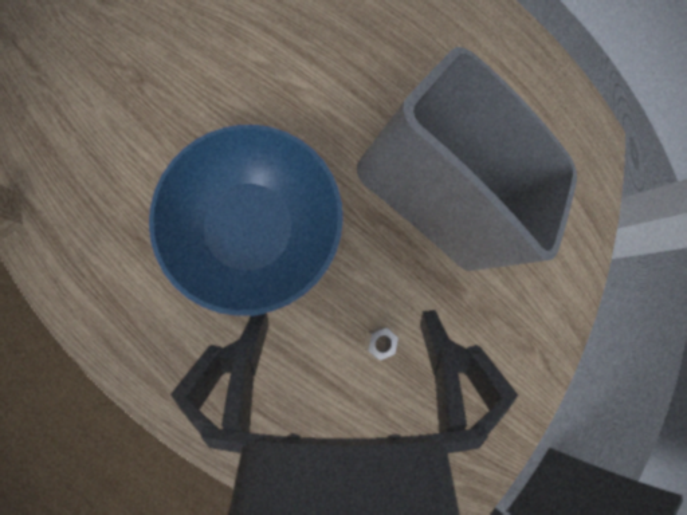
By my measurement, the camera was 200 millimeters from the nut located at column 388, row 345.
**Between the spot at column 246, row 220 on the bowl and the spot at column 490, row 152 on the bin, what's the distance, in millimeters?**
198 millimeters

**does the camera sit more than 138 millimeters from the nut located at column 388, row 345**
Yes

